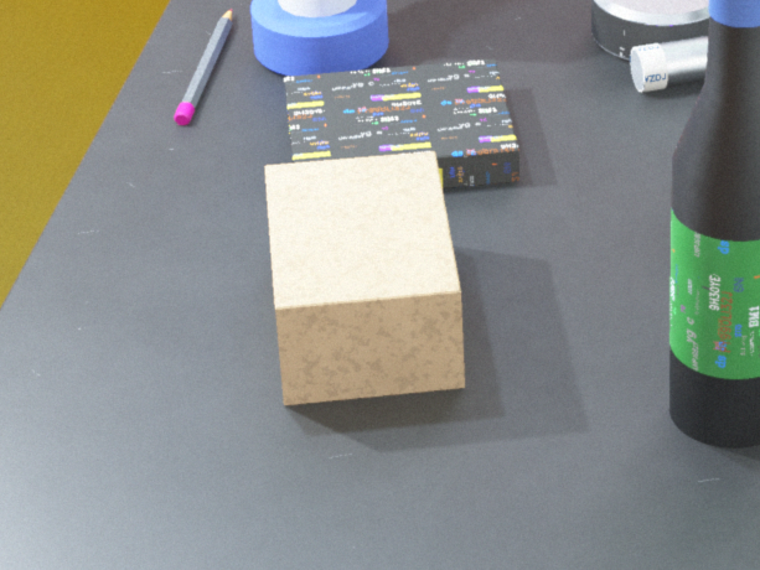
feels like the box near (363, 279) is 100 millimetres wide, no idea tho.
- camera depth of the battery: 1422 millimetres.
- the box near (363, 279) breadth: 86 millimetres.
